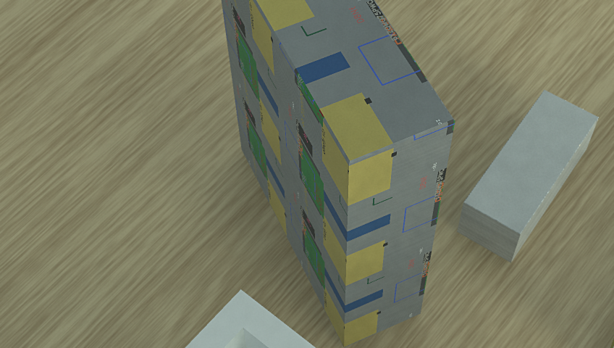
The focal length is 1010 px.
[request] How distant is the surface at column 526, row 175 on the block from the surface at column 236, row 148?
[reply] 0.197 meters
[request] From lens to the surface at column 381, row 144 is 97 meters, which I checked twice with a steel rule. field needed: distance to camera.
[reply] I think there's been a mix-up: it looks like 0.441 meters, not 97 meters.
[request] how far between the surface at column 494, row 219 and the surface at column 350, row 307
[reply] 0.113 meters
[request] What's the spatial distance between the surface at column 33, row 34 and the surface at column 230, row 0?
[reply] 0.266 meters
